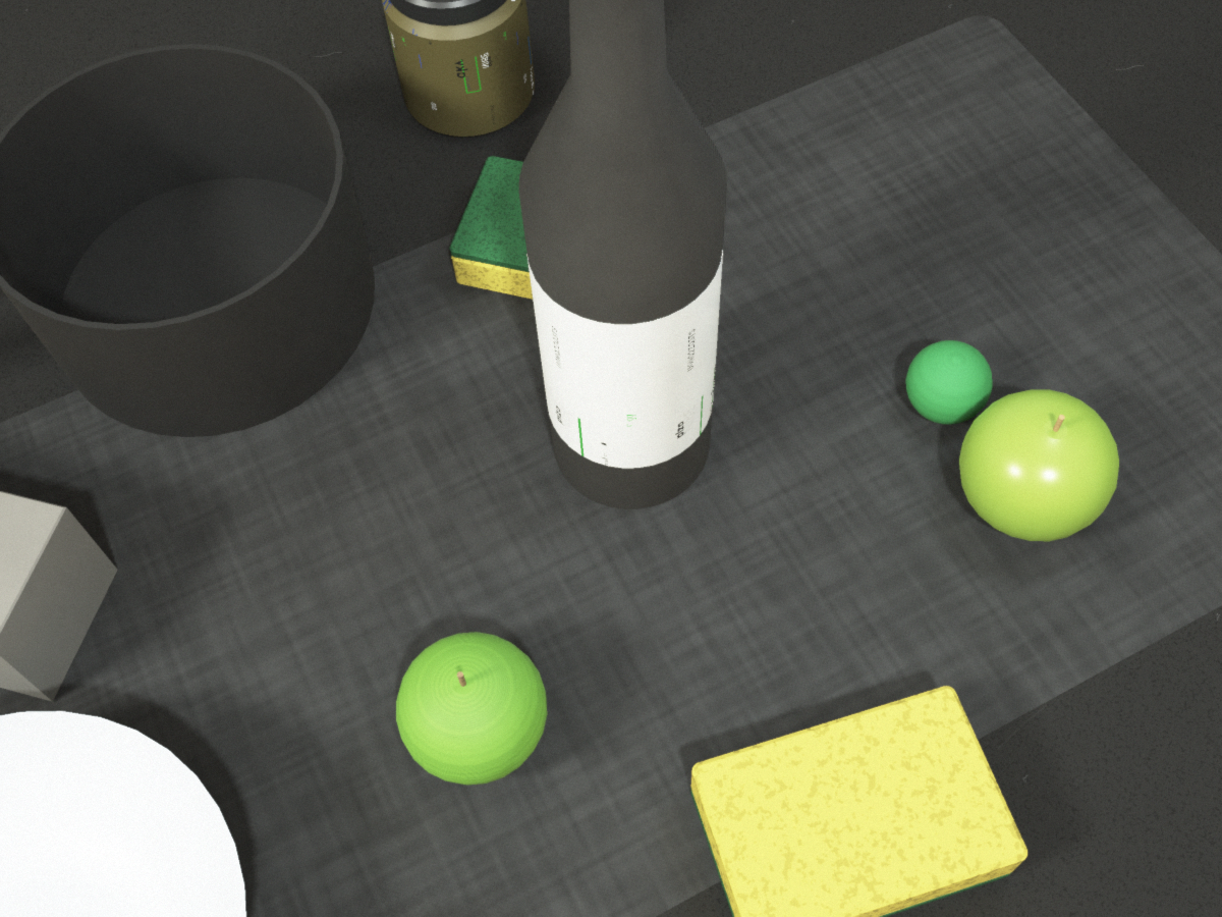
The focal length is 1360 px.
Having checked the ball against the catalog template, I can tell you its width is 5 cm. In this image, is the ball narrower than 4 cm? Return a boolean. false
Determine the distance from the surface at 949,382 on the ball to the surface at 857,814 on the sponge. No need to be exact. 26 cm
